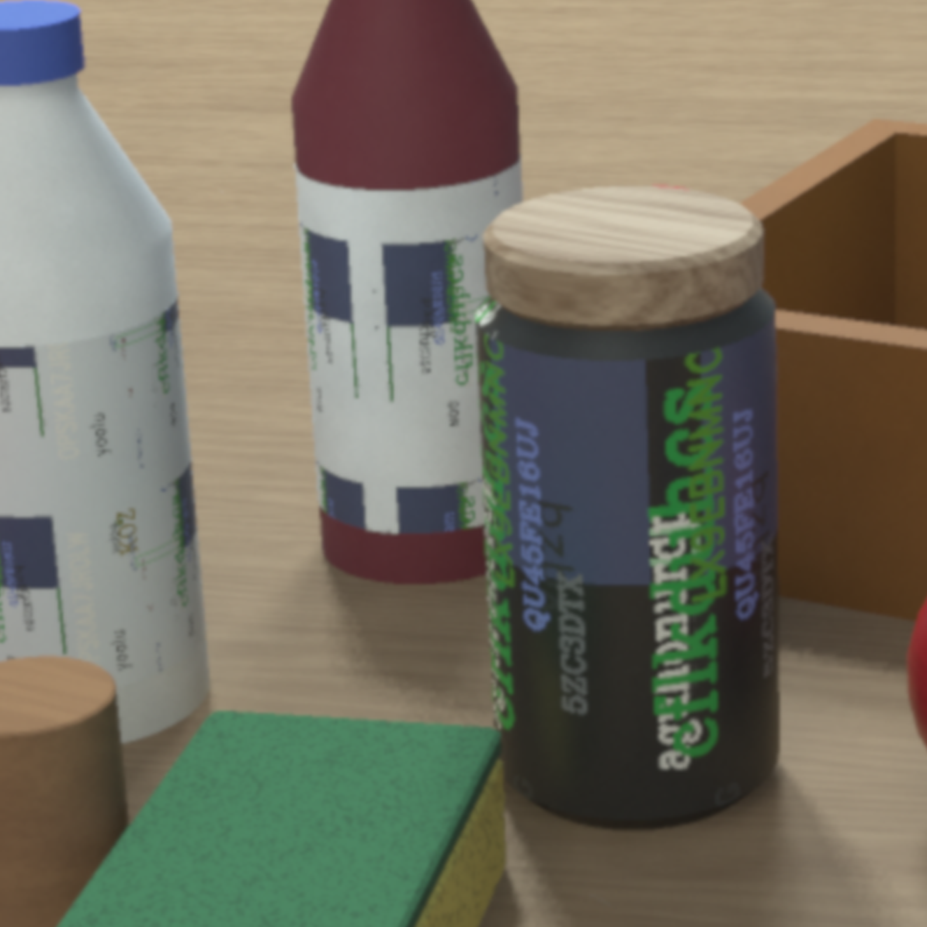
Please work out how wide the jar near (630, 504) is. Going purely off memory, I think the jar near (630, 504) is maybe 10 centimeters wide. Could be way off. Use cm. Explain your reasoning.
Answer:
Depth ≈ 62.4 cm
Opposite edges: (484, 512), (775, 505)
Apparent size = √((775 − 484)² + (512 − 505)²) = 291 px
Focal length ≈ 2860 px
Physical size = depth × apparent size ÷ focal length = 62.4 × 291 ÷ 2860 = 6.3 cm
